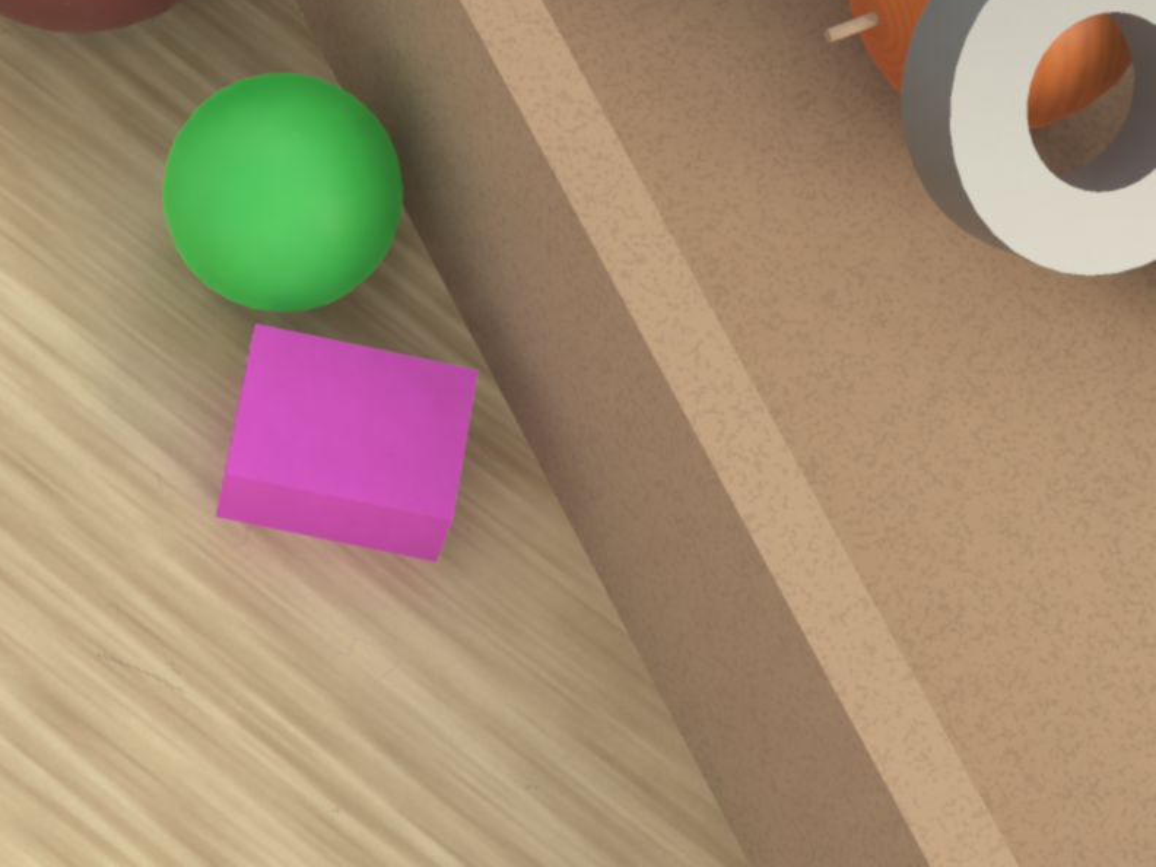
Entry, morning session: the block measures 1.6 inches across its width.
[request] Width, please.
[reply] The stated value is 1.6 inches.
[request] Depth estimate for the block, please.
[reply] The depth is 27.3 inches.
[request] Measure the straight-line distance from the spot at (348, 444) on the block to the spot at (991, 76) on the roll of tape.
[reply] Straight line: 5.1 inches.
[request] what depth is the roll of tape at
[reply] The depth is 27.1 inches.
